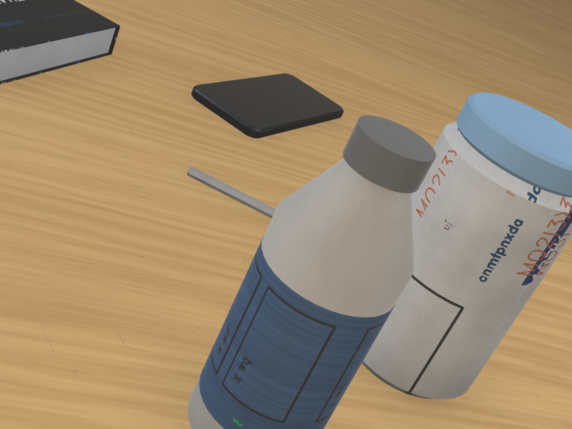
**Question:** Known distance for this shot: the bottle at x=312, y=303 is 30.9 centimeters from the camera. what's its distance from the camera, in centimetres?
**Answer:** 30.9

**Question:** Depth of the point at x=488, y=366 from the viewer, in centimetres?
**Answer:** 50.6

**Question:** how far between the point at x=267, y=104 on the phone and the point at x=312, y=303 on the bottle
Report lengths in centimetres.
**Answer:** 42.7

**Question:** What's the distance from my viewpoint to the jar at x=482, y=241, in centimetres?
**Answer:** 39.2

